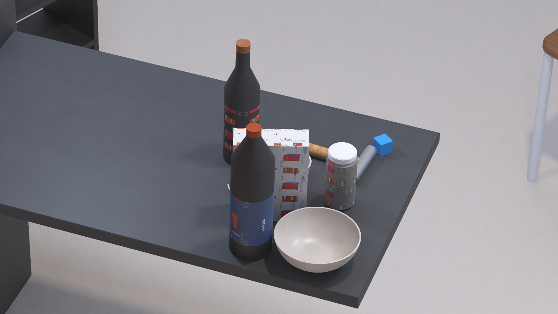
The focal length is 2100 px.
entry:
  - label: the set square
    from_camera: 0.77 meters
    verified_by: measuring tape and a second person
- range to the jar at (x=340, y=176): 4.34 meters.
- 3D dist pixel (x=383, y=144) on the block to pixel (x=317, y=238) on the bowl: 0.32 meters.
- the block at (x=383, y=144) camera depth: 4.53 meters.
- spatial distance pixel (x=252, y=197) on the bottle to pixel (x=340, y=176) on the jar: 0.25 meters.
